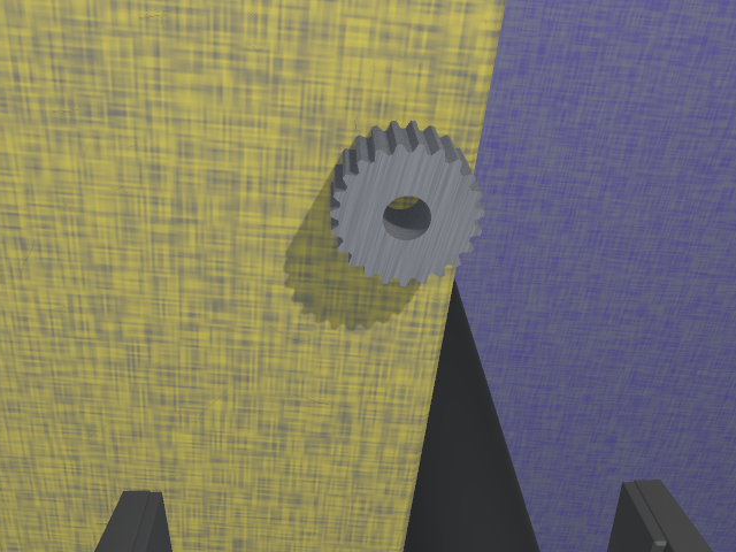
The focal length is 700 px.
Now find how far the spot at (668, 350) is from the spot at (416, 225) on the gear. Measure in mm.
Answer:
It's about 981 mm.
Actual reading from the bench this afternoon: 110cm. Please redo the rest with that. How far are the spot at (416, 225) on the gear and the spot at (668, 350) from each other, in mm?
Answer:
According to the information above, 1100 mm.
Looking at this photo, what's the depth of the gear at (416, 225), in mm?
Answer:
The depth is 235 mm.
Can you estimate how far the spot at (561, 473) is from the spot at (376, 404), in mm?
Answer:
It comes to 1146 mm.
